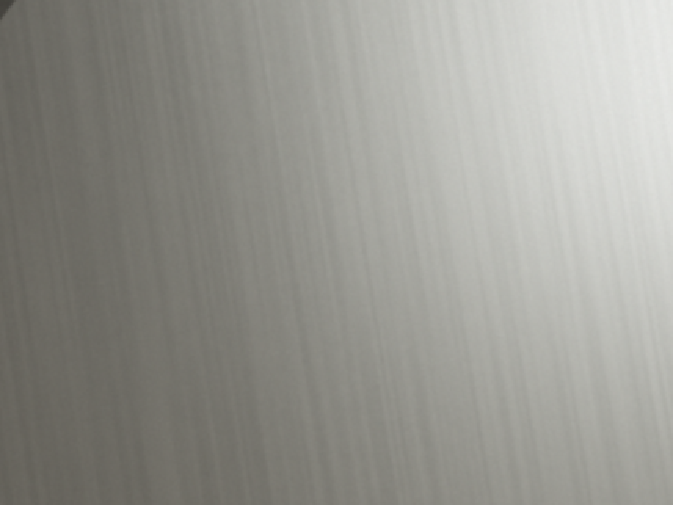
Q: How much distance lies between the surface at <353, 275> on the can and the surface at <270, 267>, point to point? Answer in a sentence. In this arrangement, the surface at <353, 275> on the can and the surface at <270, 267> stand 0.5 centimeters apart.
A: A straight line from the surface at <353, 275> on the can to the surface at <270, 267> would be 0.5 centimeters long.
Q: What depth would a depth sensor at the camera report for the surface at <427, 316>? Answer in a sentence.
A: The surface at <427, 316> is at a depth of 17.8 centimeters.
